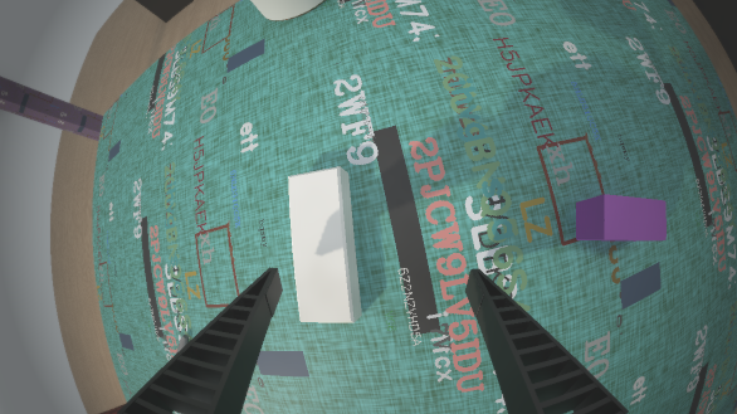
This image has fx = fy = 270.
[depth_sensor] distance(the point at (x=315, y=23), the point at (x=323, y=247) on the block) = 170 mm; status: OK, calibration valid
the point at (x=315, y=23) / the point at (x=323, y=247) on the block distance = 170 mm.
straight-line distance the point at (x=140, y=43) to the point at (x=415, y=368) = 2797 mm.
